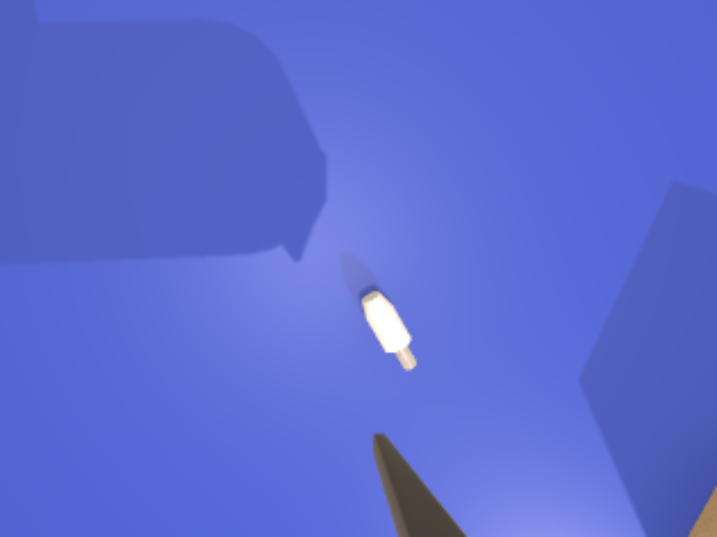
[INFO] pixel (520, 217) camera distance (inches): 9.5
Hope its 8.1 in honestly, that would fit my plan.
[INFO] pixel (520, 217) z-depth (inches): 9.5
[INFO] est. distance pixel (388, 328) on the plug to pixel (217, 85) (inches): 4.2
